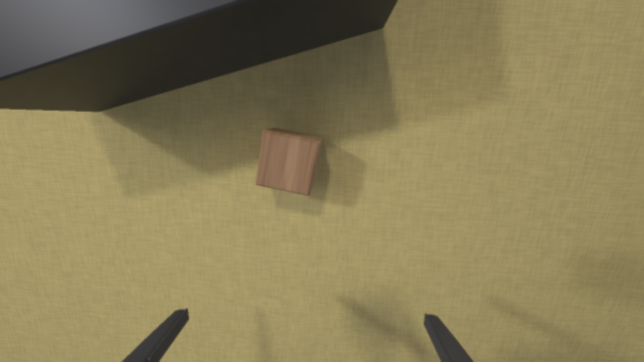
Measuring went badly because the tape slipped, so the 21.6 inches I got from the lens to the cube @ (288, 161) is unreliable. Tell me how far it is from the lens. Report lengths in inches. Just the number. 5.4
